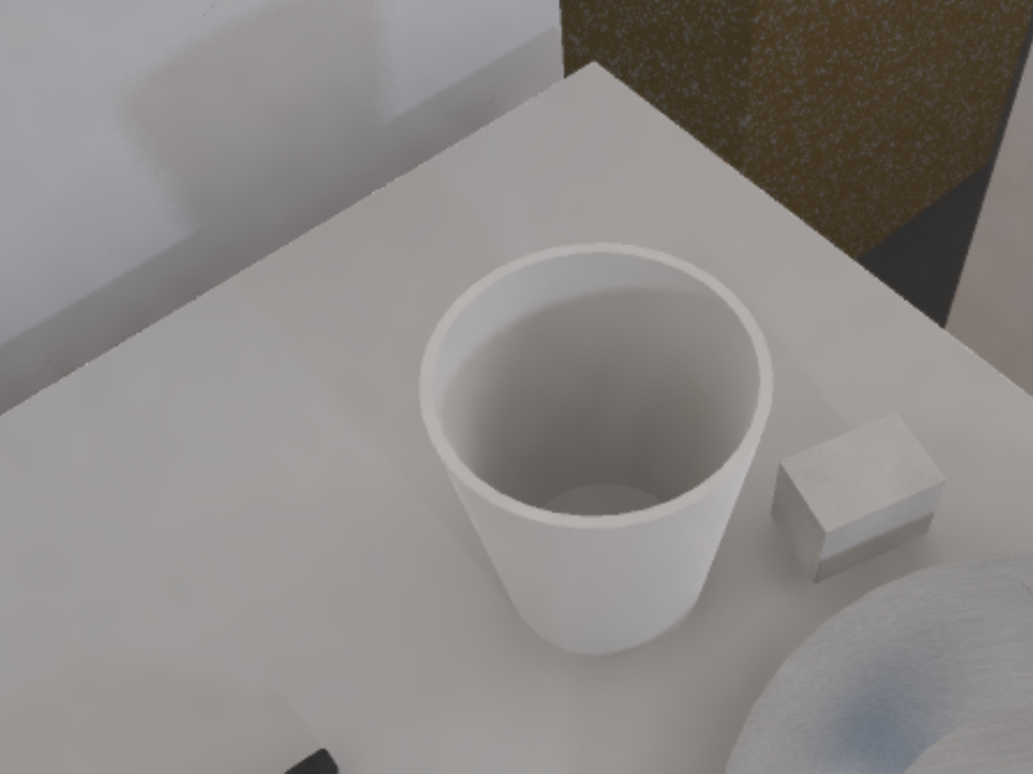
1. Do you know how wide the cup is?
About 78 millimeters across.
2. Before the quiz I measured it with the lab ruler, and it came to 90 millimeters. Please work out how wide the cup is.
90 millimeters wide.
